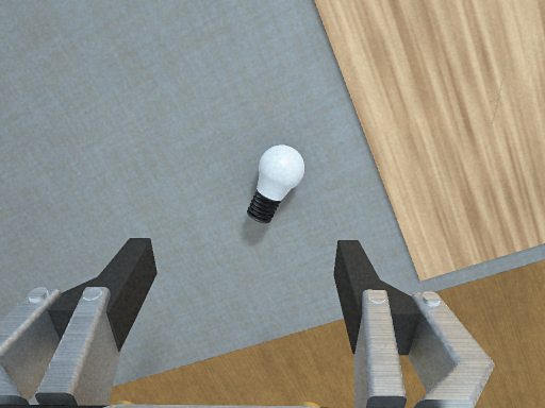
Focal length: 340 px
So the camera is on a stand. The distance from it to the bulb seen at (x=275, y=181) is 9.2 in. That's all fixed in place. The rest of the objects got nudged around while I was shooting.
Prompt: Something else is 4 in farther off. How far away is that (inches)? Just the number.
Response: 13.2

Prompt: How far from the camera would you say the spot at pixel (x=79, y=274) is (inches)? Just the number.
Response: 12.6

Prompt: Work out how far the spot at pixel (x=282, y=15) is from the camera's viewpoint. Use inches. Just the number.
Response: 9

